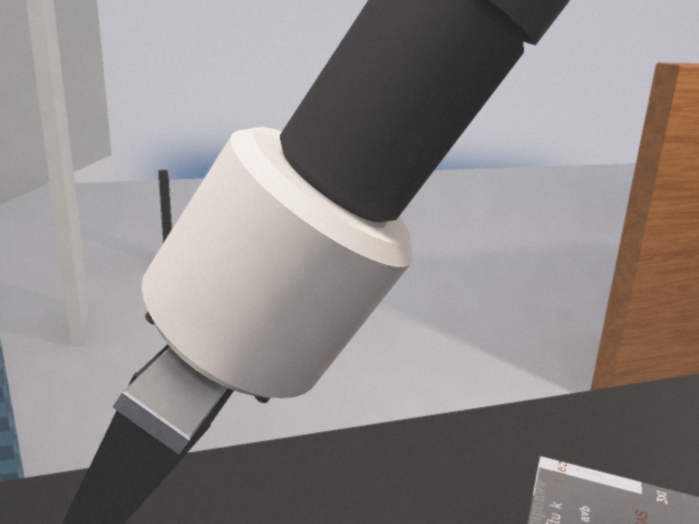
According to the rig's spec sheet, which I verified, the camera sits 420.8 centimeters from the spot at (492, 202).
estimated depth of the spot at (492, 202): 420.8 centimeters
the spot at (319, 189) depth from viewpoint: 16.9 centimeters
